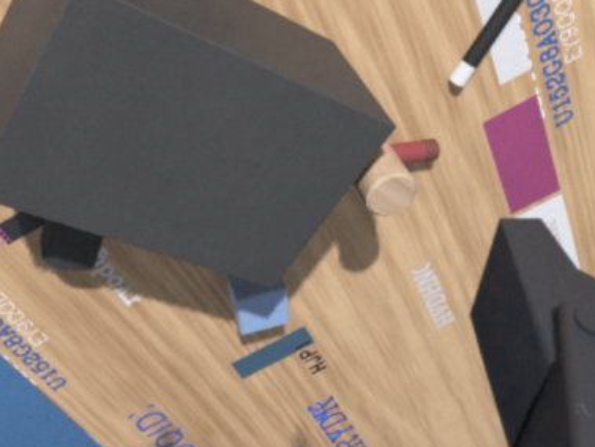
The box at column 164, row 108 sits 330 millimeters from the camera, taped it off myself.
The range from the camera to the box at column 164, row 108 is 330 millimeters.
